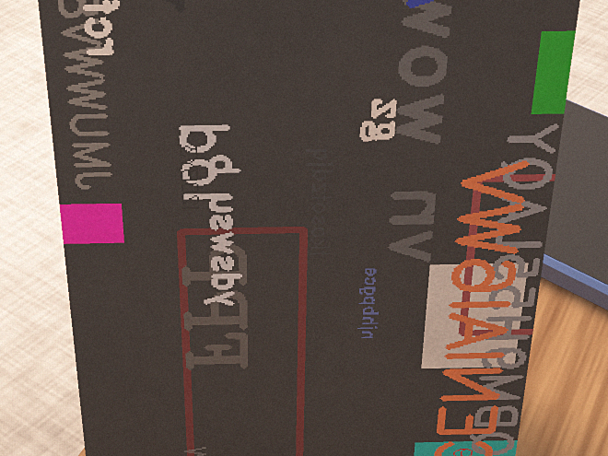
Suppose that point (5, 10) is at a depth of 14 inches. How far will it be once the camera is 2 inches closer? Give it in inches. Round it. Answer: 12 inches
